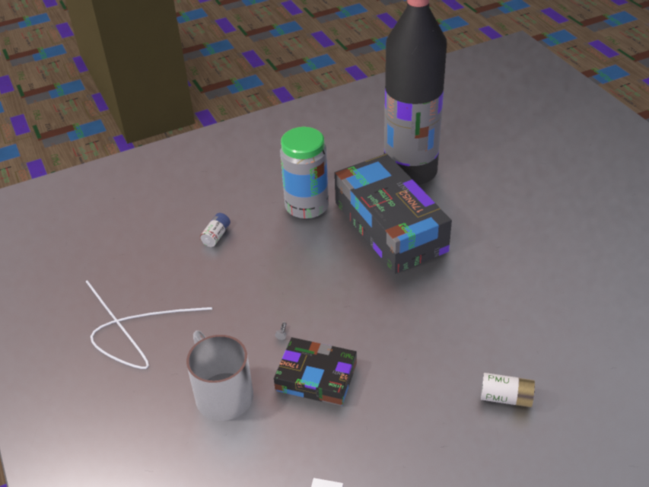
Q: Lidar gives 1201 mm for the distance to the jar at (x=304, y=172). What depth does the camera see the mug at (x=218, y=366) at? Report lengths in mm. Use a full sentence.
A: The camera depth at the mug at (x=218, y=366) is 1044 mm.
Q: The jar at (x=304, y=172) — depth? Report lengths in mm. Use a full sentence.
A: Along the camera's viewing axis, the jar at (x=304, y=172) is 1201 mm out.
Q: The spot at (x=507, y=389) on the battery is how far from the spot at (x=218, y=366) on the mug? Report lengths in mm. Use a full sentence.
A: Measured in 3D, the distance from the spot at (x=218, y=366) on the mug to the spot at (x=507, y=389) on the battery is 359 mm.
